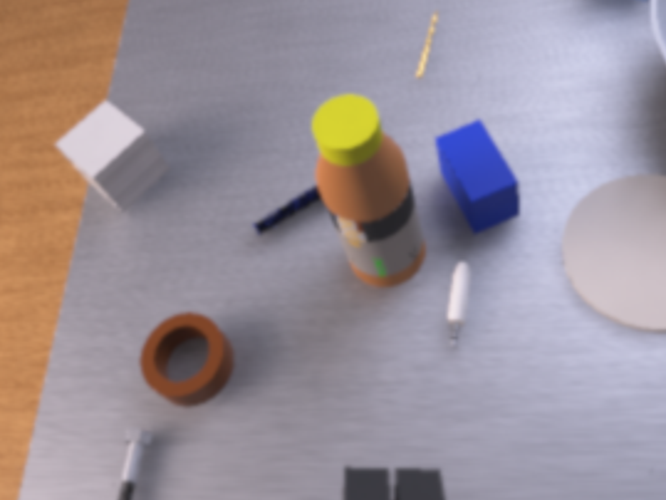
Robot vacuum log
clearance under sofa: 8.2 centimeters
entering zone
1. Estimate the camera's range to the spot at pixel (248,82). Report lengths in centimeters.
approximately 52.9 cm
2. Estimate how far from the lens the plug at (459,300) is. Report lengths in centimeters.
approximately 41.3 cm
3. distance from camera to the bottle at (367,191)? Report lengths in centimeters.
approximately 35.2 cm
